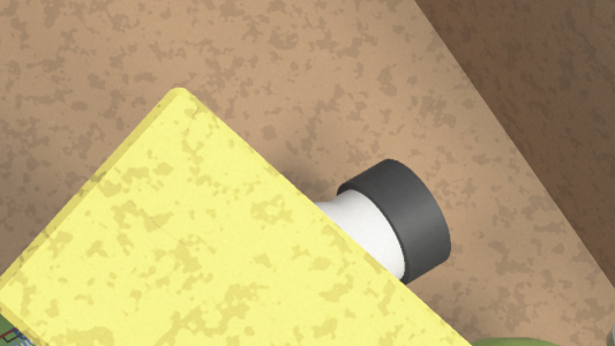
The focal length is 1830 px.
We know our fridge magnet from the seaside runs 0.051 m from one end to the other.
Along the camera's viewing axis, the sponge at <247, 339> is 0.379 m out.
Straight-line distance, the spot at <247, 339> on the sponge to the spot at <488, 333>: 0.131 m.
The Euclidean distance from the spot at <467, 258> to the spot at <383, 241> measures 0.057 m.
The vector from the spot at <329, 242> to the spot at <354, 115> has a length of 0.128 m.
